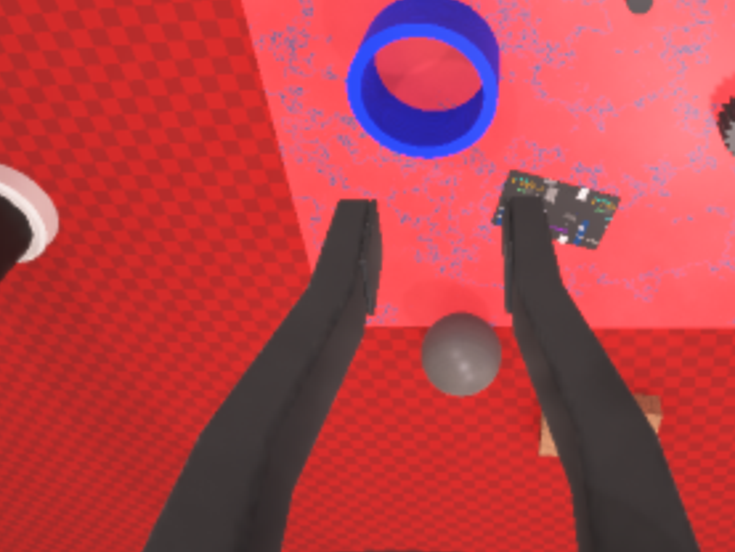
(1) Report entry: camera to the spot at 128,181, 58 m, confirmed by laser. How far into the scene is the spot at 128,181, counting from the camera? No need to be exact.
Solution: About 58 cm, going by the photo. Is 58 m a typo?
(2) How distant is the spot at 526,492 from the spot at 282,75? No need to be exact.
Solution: 51 cm.
